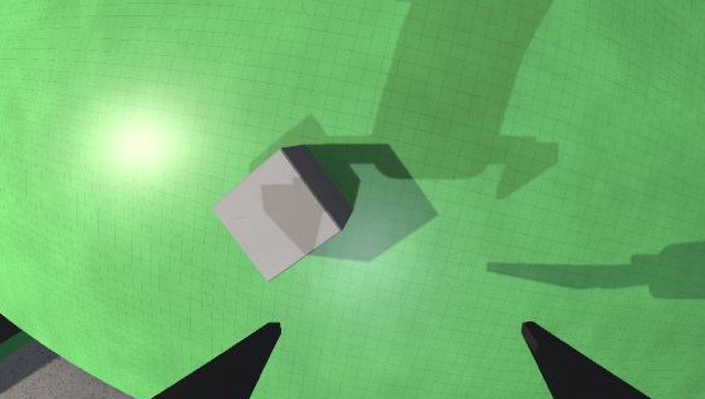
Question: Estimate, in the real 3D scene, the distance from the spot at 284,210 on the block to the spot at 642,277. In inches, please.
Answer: 8.9 in

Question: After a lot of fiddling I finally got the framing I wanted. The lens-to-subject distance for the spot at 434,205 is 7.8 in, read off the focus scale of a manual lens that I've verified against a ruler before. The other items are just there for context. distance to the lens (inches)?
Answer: 7.8 in

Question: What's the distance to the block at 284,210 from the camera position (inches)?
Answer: 6.3 in

